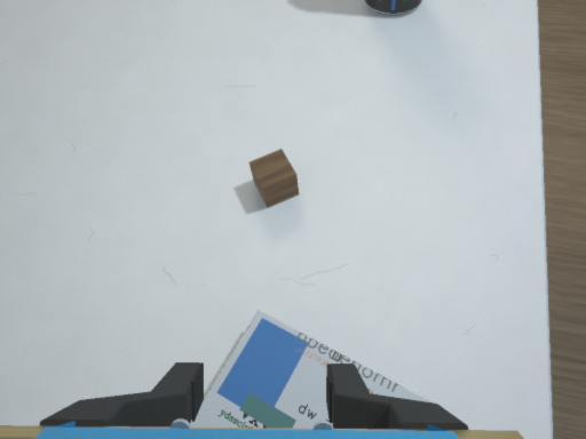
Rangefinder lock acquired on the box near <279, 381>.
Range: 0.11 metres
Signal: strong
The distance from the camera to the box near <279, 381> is 0.11 metres.
